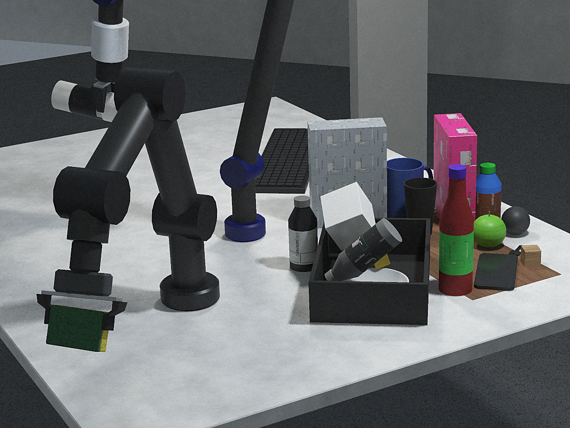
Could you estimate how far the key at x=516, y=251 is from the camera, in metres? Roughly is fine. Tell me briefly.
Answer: Looks like 2.4 m.
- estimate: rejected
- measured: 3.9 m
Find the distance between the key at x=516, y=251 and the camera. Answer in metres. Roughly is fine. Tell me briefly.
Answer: The camera is 3.9 m from the key at x=516, y=251.
